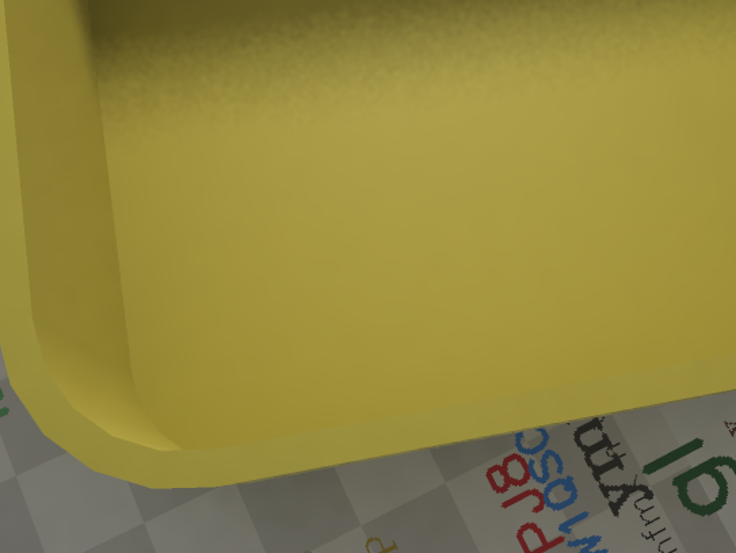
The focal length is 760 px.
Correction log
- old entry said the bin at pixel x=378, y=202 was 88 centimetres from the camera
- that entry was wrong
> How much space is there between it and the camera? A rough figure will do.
24 centimetres.
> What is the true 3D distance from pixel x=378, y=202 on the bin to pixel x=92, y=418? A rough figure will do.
12 centimetres.
